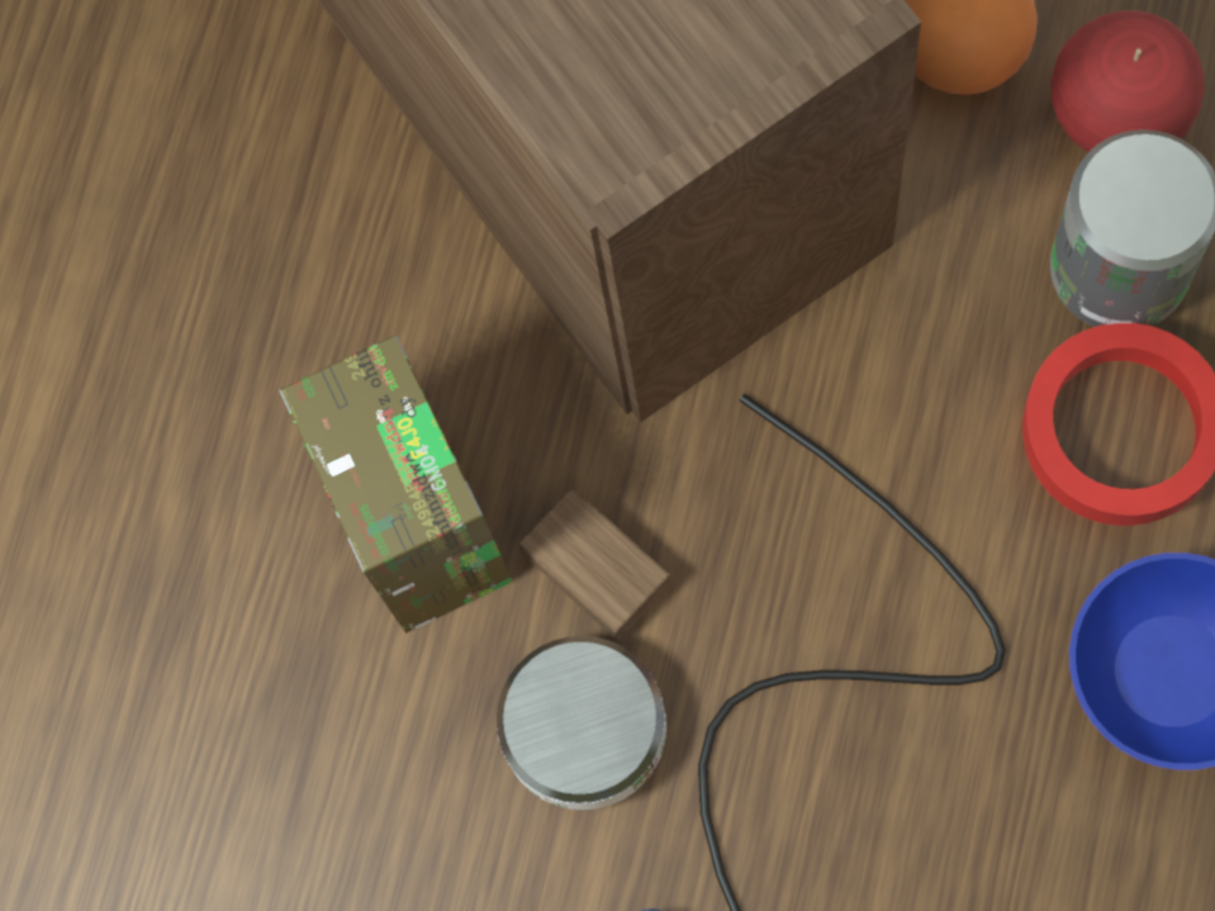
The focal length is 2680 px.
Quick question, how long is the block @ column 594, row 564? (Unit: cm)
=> Around 7 cm long.
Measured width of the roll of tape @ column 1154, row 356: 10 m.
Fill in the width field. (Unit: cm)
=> It looks closer to 10 cm, so I'd double-check that 10 m.
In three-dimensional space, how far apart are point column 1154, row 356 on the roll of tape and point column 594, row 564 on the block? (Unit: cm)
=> Estimated: 31 cm.
